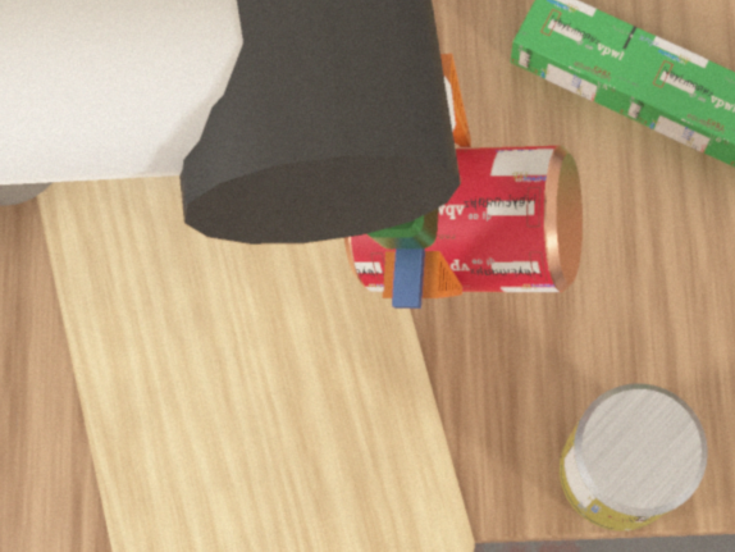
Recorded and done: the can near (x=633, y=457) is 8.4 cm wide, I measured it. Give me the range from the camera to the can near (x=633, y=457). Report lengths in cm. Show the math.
Real size = 8.4 cm (your figure)
Edge pixels: (595, 399), (666, 512)
Size in the image = √((666 − 595)² + (512 − 399)²) = 133 px
Focal length ≈ 1500 px
Depth = focal length × real size ÷ size in the image = 1500 × 8.4 ÷ 133 = 94.7 cm
